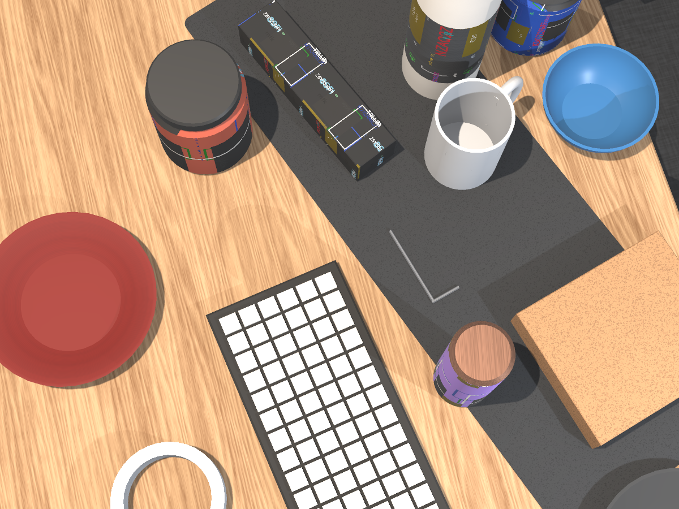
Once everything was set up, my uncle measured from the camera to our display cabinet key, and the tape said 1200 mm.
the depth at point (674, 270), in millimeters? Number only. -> 989
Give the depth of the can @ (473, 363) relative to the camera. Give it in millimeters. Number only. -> 861
